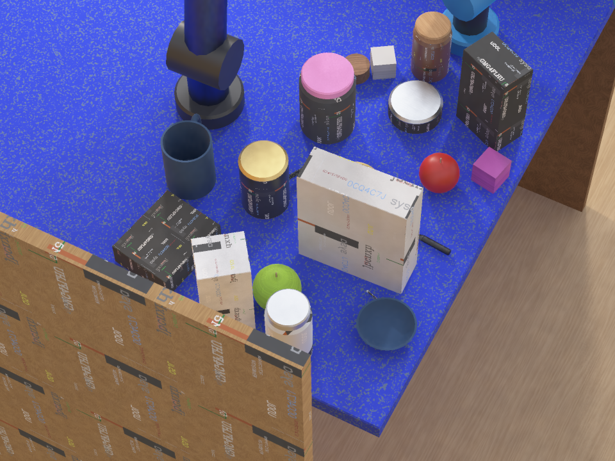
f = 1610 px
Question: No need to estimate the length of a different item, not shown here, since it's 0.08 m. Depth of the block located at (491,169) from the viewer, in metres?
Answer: 2.42 m

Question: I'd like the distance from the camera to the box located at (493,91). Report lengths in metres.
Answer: 2.38 m

